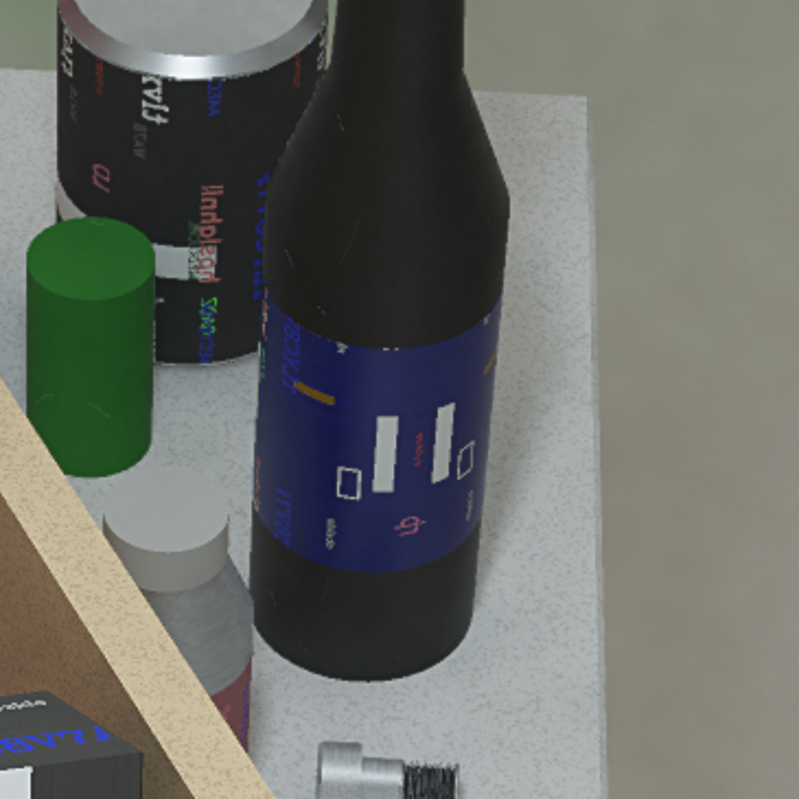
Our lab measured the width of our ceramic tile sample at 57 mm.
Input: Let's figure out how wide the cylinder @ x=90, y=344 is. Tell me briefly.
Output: Around 34 mm, I'd say.
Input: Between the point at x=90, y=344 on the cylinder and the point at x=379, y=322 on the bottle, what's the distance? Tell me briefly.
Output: I'd say 129 mm.
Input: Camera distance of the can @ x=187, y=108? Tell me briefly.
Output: Depth: 1158 mm.
